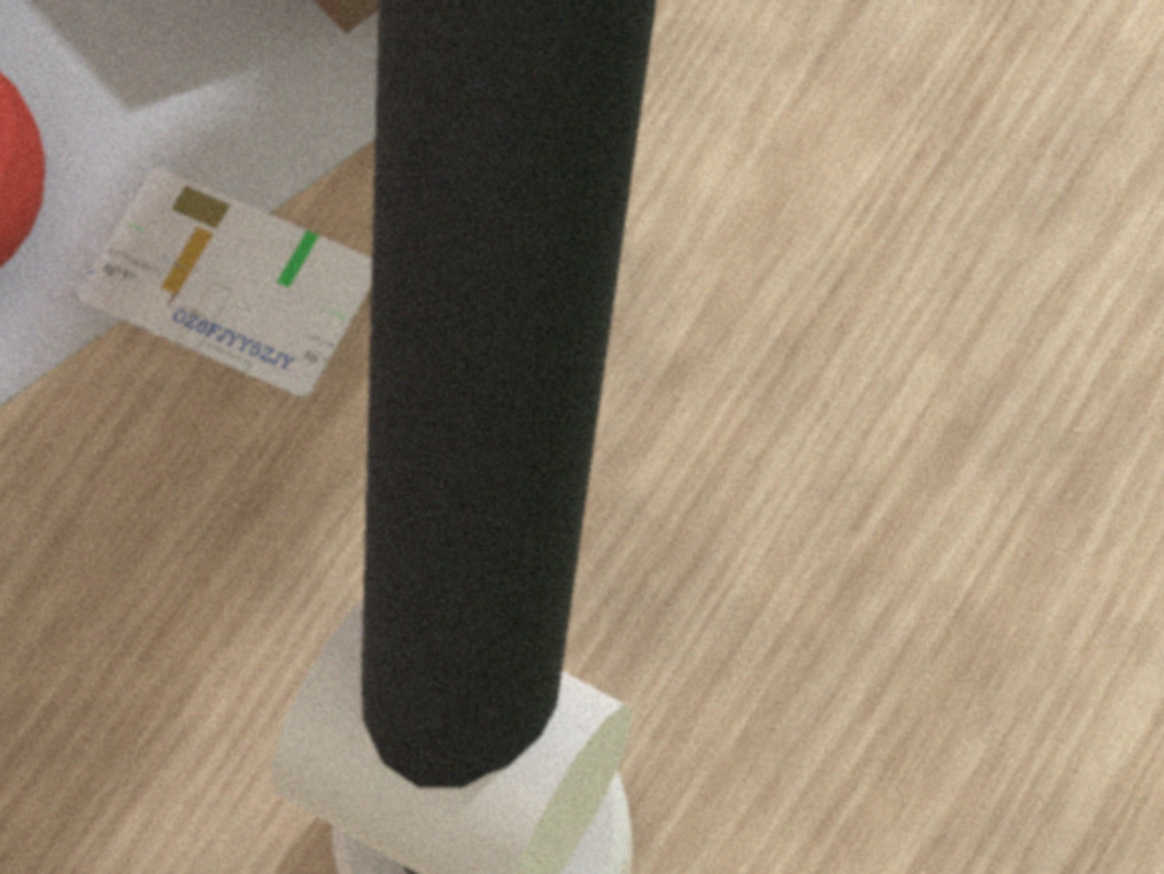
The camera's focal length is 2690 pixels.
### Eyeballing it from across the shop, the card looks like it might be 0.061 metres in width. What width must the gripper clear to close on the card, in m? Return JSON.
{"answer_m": 0.053}

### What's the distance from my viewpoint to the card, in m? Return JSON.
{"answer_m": 0.88}

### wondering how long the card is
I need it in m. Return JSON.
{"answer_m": 0.084}

